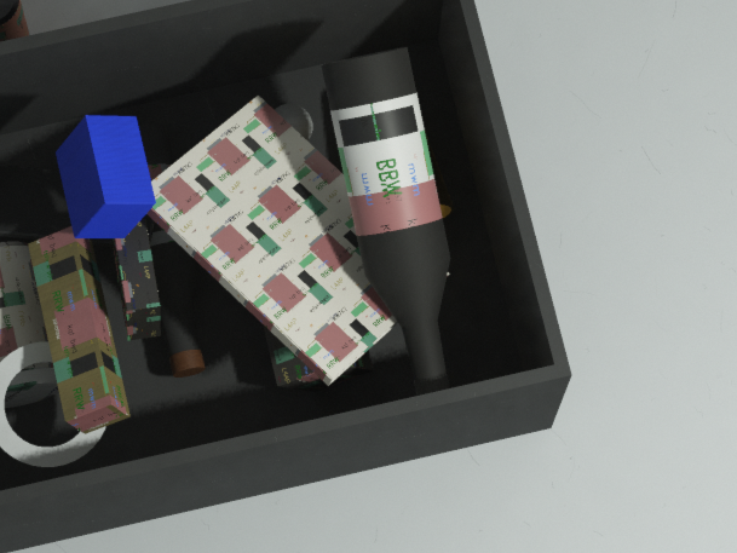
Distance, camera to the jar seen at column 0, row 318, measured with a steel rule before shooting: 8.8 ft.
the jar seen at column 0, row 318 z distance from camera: 8.8 ft
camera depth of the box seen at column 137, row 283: 8.6 ft
